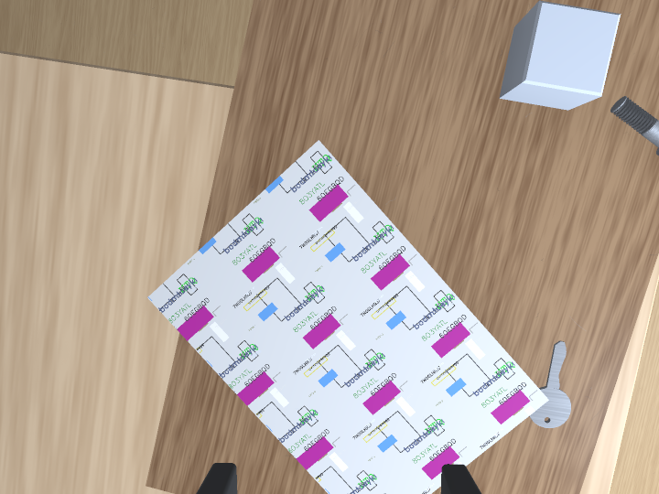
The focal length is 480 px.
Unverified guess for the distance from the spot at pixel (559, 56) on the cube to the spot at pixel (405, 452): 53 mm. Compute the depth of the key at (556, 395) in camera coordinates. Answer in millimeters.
321 mm
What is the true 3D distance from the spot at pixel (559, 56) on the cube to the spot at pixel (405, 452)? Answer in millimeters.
245 mm
